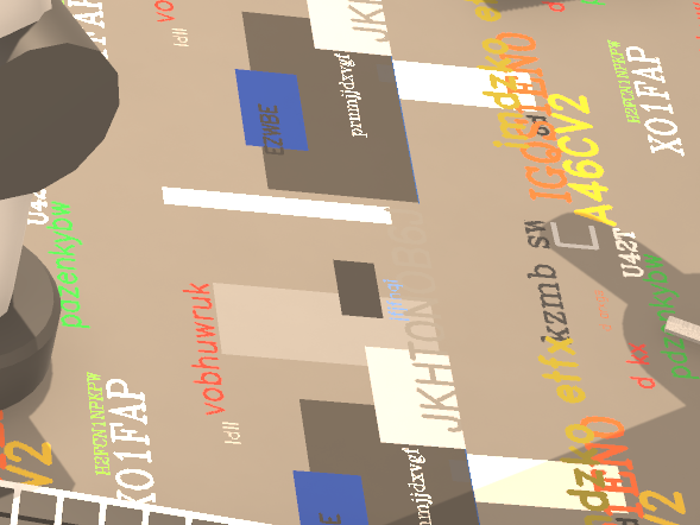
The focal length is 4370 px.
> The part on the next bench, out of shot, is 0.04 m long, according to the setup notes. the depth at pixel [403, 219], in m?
2.13
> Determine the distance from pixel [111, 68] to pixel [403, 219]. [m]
0.3
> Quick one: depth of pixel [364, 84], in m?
2.21
